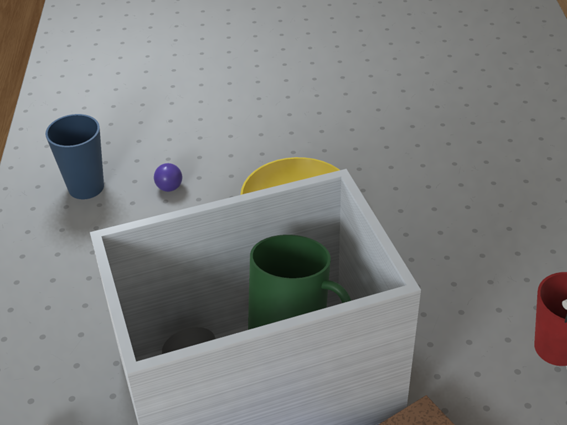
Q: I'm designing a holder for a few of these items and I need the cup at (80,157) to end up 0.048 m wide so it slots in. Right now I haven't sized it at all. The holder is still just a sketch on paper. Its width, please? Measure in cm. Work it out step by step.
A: Distance ≈ 128.2 cm
Edges: (57, 165), (101, 147)
Size in pixels = √((101 - 57)² + (165 - 147)²) = 48 px
Focal length ≈ 890 px
Actual size = distance × size in pixels / focal length = 128.2 × 48 / 890 = 6.9 cm
